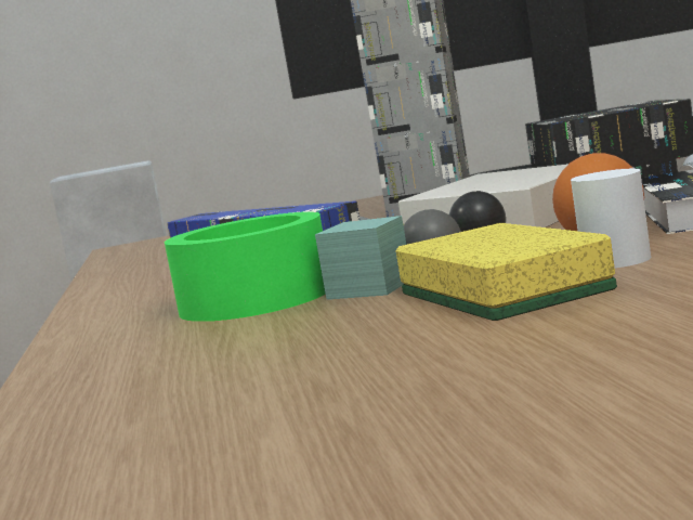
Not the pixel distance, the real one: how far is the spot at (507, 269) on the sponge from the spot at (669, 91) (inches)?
Around 178.5 inches.
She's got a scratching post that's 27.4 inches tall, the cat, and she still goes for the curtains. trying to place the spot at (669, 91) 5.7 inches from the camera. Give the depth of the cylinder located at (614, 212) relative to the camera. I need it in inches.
Around 21.8 inches.
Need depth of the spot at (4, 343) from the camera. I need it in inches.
Around 135.4 inches.
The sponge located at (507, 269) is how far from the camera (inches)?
Around 19.1 inches.
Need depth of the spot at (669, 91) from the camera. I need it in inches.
Around 185.5 inches.
